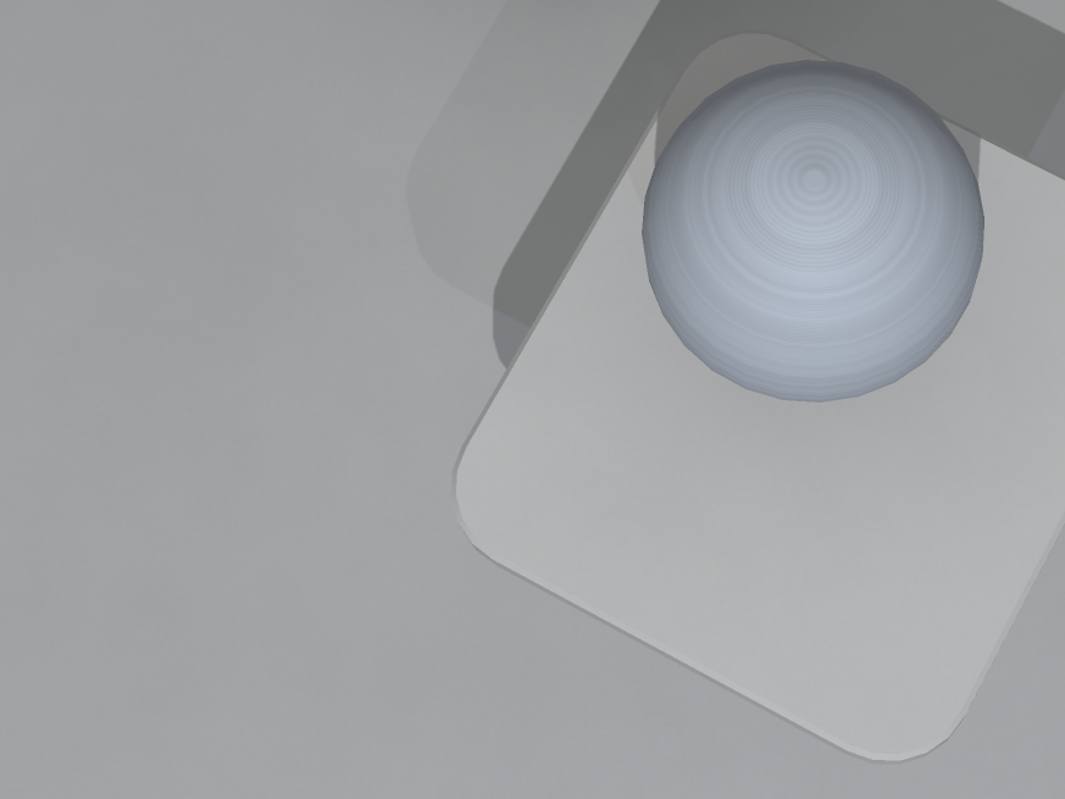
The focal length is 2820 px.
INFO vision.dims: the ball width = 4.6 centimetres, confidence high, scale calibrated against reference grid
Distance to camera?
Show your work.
Real size = 4.6 cm (given)
Edges: (646, 256), (981, 205)
Size in pixels = sqrt((981 - 646)**2 + (256 - 205)**2) = 339 px
Distance from the camera = focal length * real size / size in pixels = 2820 * 4.6 / 339 = 38.3 cm
